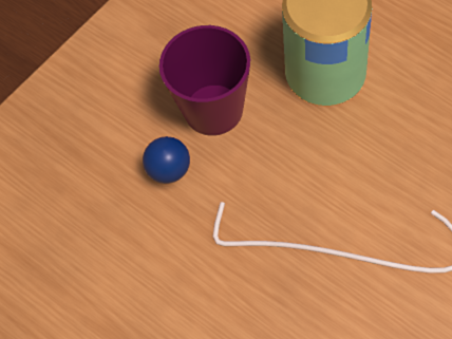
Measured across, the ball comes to 3.8 centimetres.
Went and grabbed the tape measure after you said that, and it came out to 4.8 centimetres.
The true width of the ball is 4.8 centimetres.
